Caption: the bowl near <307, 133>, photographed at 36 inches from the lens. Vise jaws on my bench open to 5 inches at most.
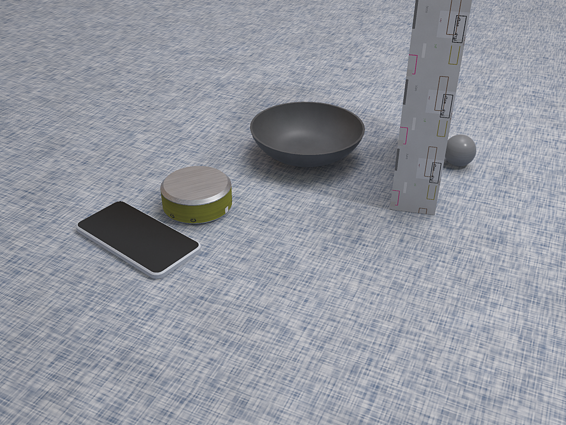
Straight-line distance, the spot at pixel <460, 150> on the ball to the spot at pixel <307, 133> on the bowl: 9 inches.
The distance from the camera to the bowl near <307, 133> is 36 inches.
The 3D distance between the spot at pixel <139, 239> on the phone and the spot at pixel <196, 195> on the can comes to 3 inches.
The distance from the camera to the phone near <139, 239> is 28 inches.
